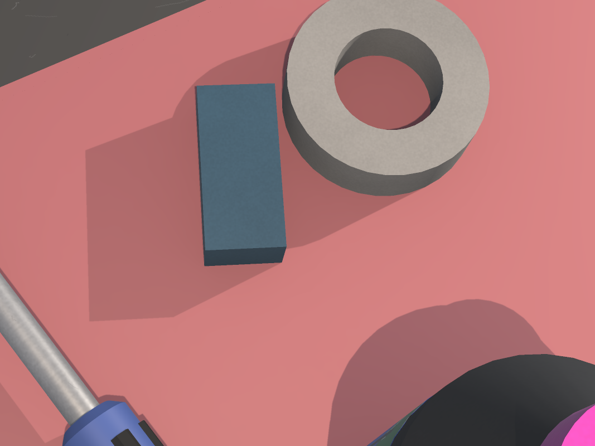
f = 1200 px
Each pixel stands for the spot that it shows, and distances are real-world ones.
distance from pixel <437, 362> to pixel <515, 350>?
2 centimetres
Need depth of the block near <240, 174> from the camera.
34 centimetres
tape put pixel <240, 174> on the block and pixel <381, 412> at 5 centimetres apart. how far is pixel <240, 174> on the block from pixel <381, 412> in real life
5 centimetres
